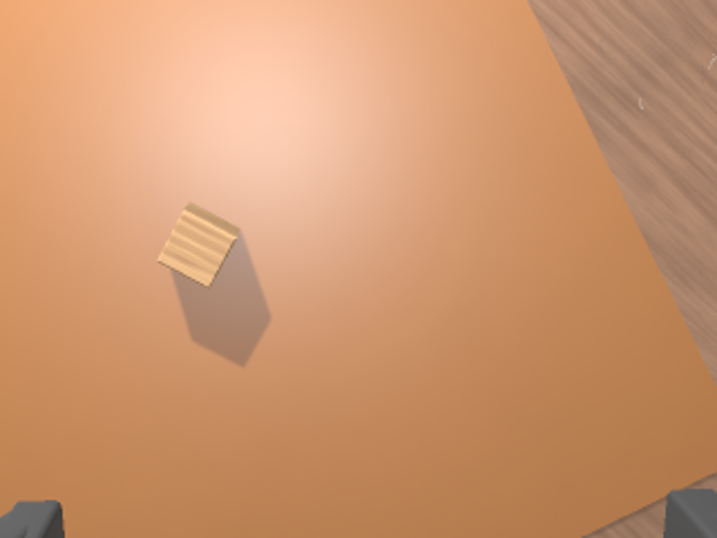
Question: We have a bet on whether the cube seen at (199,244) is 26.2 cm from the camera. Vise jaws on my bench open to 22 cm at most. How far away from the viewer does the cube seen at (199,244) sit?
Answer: 37.4 cm

